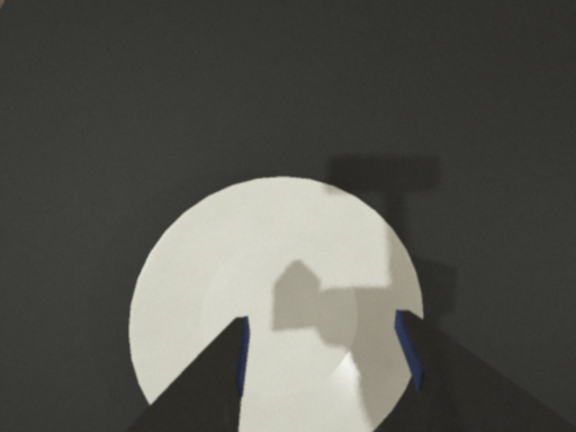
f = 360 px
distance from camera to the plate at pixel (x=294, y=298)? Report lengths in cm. about 27.6 centimeters
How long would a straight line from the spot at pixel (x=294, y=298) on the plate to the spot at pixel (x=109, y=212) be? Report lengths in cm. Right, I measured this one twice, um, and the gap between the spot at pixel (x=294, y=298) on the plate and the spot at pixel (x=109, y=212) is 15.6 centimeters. 15.6 centimeters
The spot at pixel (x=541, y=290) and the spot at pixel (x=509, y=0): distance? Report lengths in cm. about 25.6 centimeters
